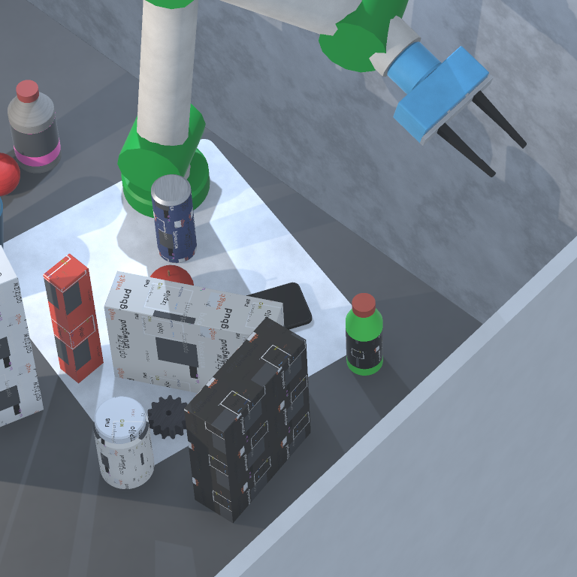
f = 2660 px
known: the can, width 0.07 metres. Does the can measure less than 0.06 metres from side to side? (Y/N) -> N
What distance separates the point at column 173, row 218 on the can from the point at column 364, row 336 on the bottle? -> roughly 0.42 metres
